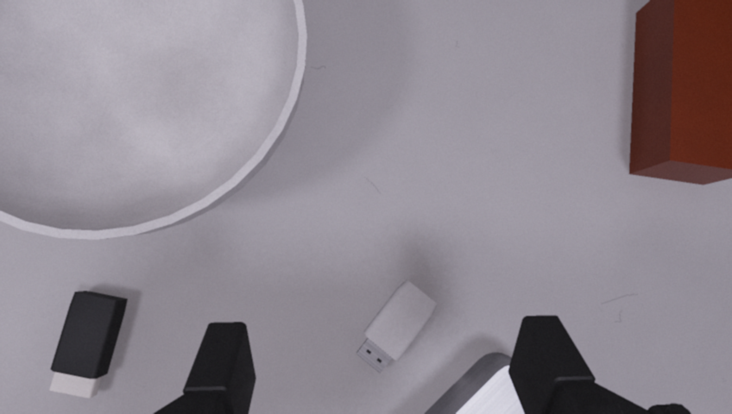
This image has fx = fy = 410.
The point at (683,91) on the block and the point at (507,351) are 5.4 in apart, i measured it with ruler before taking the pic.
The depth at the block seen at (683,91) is 7.1 in.
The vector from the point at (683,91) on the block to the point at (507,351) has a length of 5.4 in.
